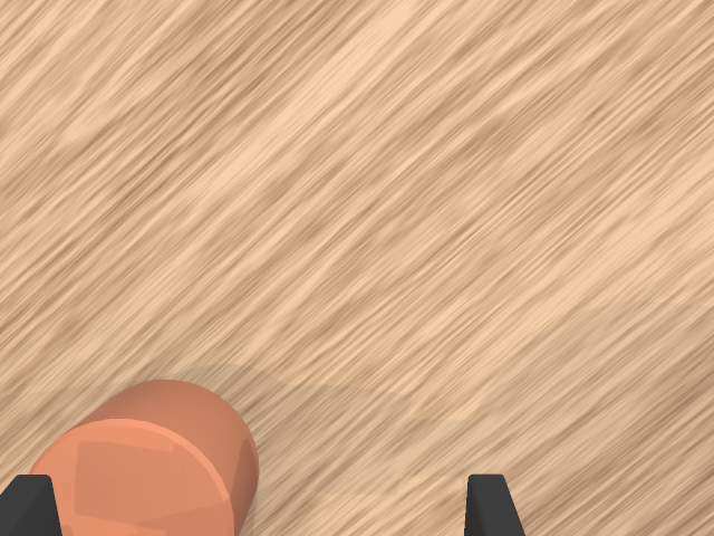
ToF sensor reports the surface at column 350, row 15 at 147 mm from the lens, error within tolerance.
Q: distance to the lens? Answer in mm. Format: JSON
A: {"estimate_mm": 147}
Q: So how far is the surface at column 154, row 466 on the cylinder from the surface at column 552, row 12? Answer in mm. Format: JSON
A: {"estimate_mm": 140}
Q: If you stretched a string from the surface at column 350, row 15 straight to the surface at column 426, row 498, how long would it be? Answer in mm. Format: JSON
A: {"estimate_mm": 126}
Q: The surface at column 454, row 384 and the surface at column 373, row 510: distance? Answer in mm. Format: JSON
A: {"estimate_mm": 41}
